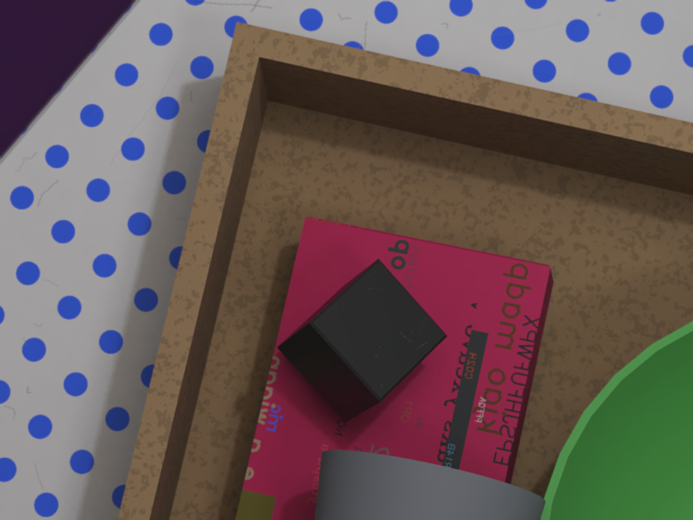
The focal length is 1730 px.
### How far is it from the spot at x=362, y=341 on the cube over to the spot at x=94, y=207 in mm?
150 mm.

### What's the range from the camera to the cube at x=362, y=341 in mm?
576 mm.

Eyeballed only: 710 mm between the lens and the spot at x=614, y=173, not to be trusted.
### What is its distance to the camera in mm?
665 mm.

